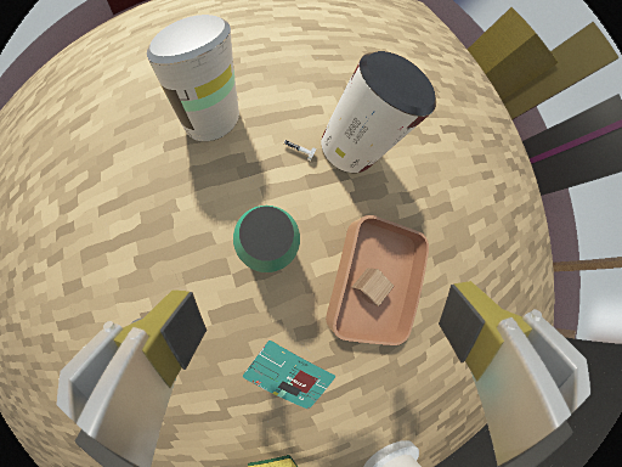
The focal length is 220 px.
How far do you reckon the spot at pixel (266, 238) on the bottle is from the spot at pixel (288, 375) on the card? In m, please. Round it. 0.16 meters
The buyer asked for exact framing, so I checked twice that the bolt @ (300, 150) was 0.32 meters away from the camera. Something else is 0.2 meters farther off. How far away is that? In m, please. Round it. 0.52 meters
